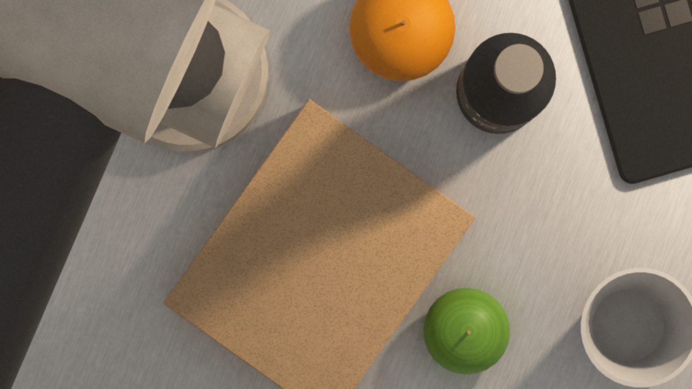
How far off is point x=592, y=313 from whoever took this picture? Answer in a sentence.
The camera is 1.96 m from point x=592, y=313.
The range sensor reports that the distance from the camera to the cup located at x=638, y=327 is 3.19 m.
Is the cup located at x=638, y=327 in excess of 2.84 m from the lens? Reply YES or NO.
YES
